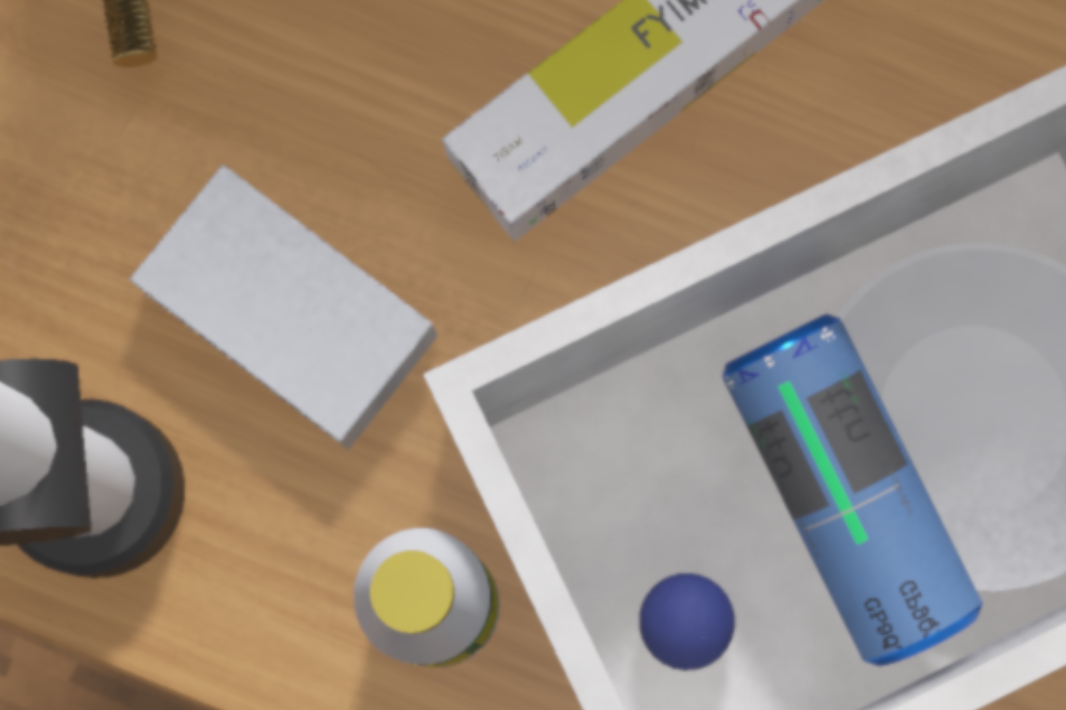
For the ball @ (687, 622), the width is 38 mm.
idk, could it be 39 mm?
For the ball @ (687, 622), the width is 38 mm.
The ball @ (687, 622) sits 913 mm from the camera.
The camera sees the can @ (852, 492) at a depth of 882 mm.
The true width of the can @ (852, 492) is 51 mm.
